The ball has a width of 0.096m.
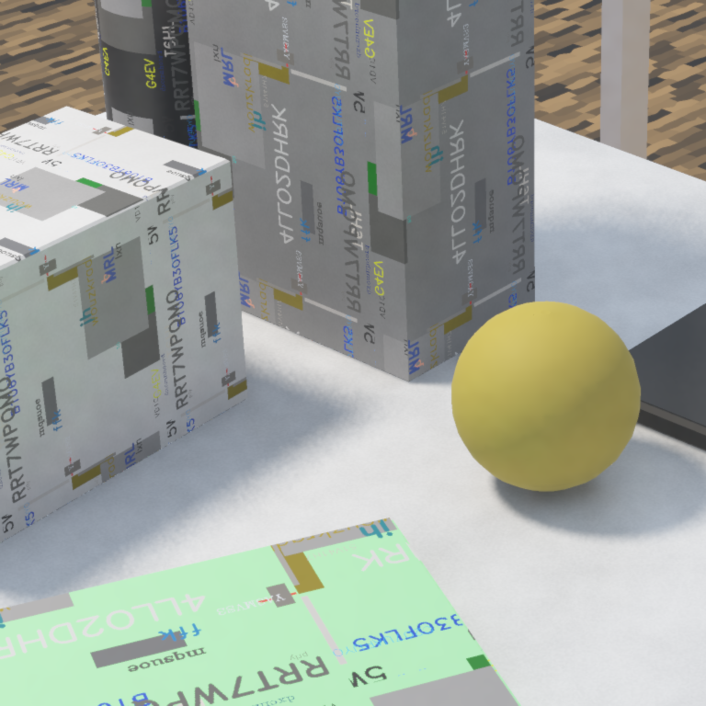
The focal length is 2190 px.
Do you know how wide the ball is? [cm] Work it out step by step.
Actual span = 9.6 cm (given)
So the width is 9.6 cm.
